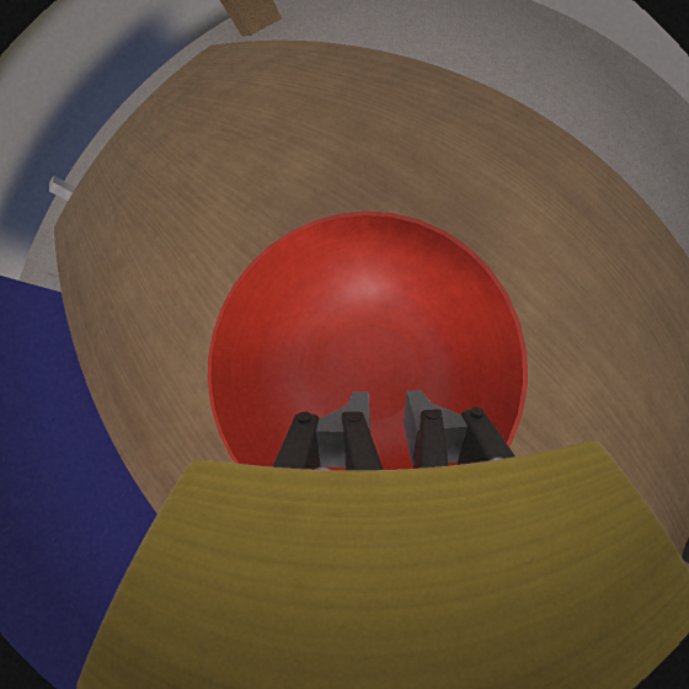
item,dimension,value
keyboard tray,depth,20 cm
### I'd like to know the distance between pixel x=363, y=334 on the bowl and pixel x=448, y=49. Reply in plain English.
Close to 195.4 cm.

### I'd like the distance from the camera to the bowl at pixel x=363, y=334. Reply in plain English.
It's 21.1 cm away.

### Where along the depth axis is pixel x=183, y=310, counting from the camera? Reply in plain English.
25.7 cm.

